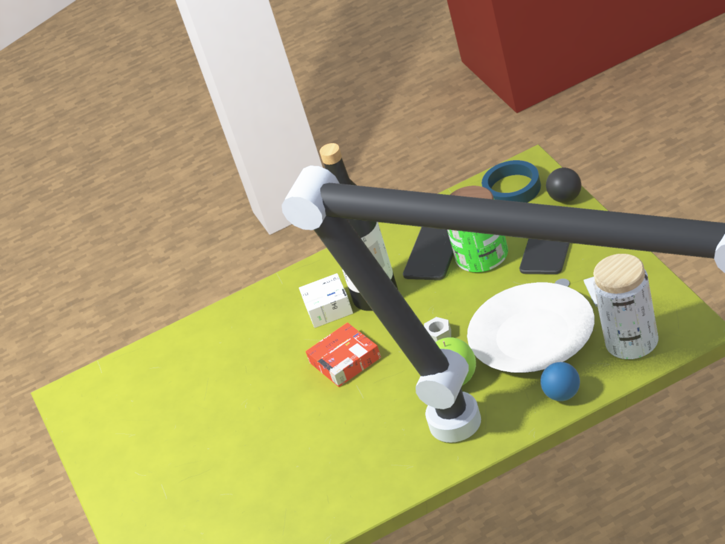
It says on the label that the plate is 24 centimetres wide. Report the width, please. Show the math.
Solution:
True size = 24.0 cm (as stated)
So the width is 24.0 cm.
